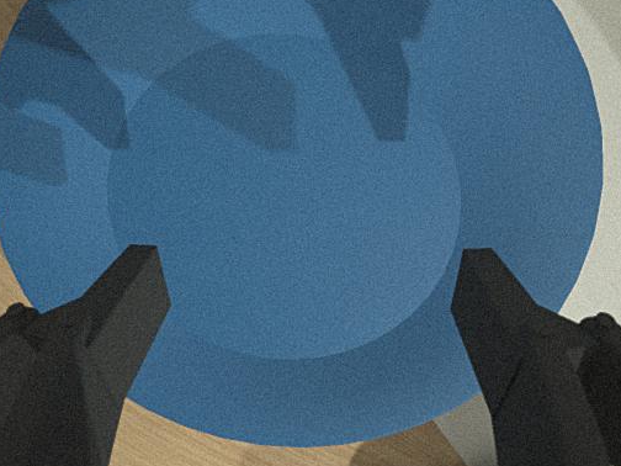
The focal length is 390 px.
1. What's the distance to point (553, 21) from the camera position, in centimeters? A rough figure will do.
8
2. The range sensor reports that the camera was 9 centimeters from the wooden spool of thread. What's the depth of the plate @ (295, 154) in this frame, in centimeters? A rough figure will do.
12
